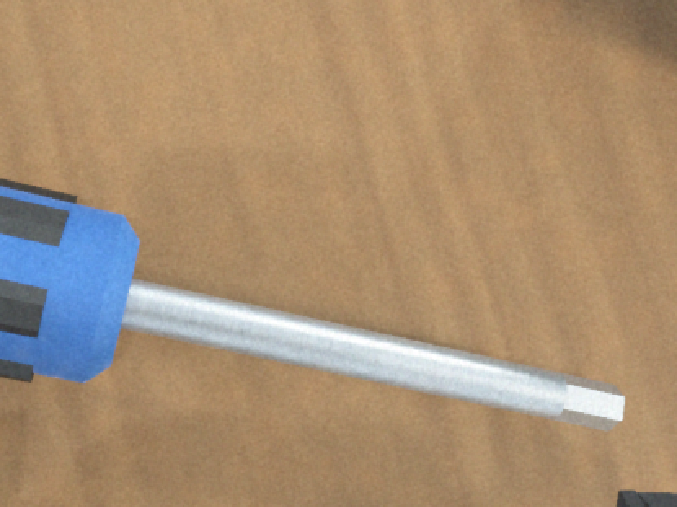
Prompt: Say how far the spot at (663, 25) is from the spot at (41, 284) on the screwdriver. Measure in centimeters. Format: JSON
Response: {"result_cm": 12.2}

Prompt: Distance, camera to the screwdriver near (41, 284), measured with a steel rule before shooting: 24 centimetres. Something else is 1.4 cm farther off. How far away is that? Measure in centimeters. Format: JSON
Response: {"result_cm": 25.4}

